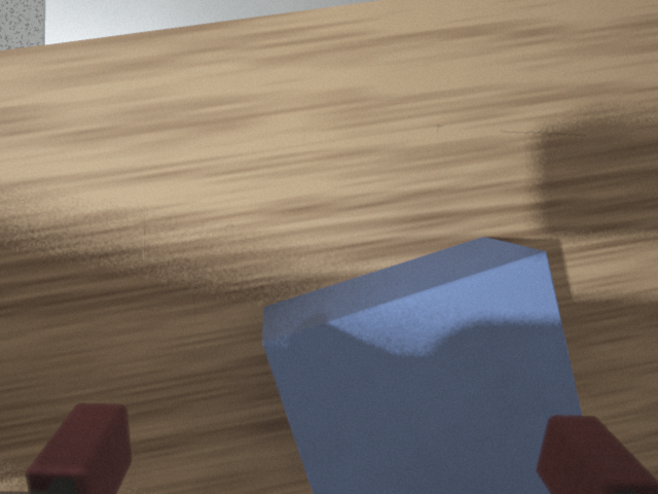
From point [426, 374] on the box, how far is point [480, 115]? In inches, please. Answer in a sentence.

A string stretched from point [426, 374] on the box to point [480, 115] would measure 4.8 in.

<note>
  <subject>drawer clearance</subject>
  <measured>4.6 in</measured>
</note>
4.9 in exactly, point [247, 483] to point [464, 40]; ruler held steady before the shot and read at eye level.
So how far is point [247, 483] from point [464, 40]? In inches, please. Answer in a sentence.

Going straight from point [247, 483] to point [464, 40] covers 4.9 in.

